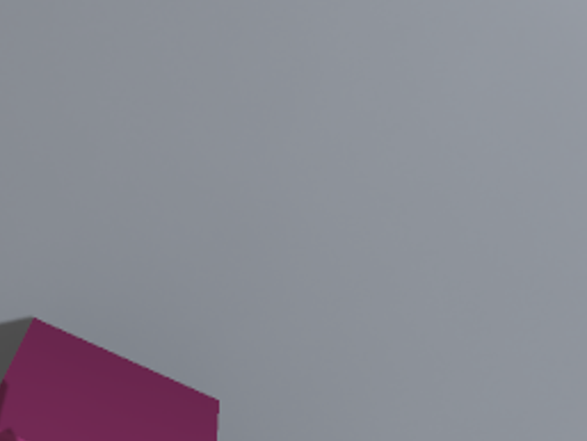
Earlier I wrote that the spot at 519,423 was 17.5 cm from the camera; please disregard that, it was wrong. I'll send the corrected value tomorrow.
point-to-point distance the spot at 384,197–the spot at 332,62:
2.3 cm.
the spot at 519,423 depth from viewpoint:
17.4 cm.
